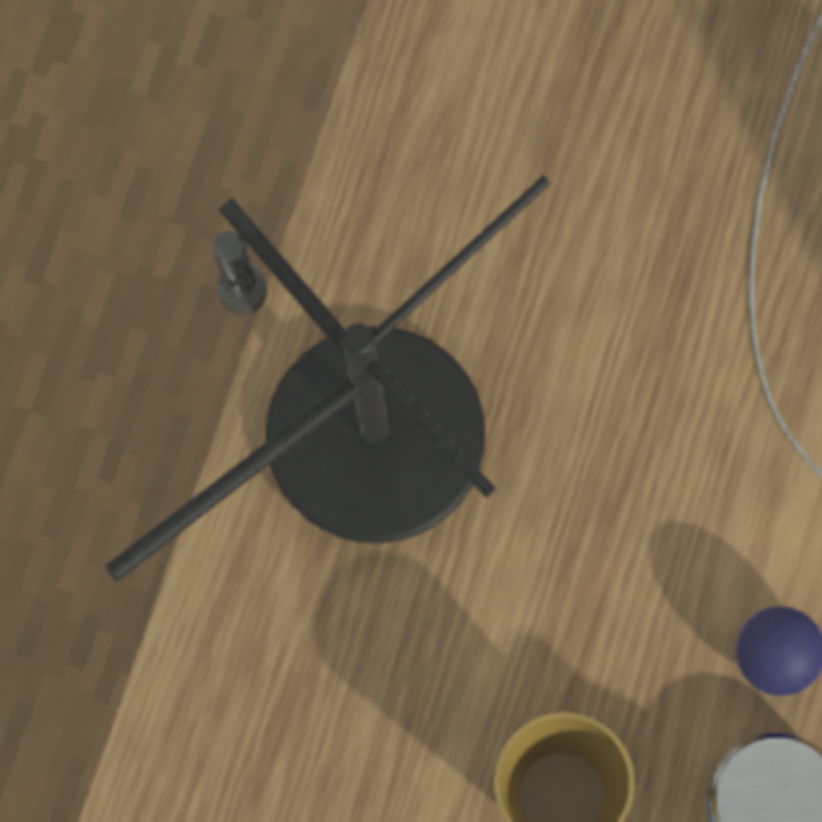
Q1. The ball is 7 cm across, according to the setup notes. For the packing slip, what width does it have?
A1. 7 cm

